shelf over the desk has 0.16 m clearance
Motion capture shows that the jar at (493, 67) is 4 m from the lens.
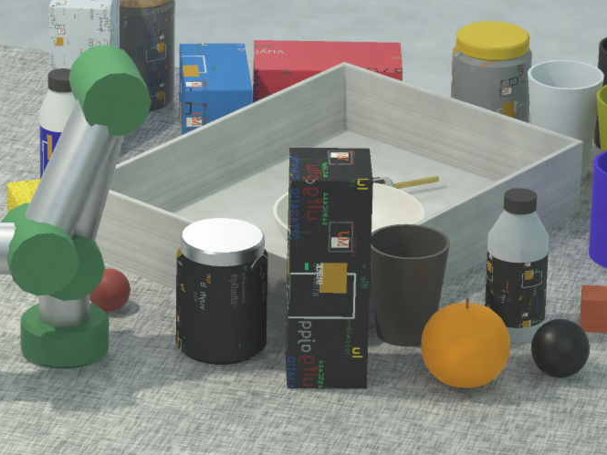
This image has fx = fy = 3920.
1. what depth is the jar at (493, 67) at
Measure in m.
The depth is 4 m.
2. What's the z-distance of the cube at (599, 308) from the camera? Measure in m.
3.64 m.
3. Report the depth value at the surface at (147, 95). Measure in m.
That's 3.47 m.
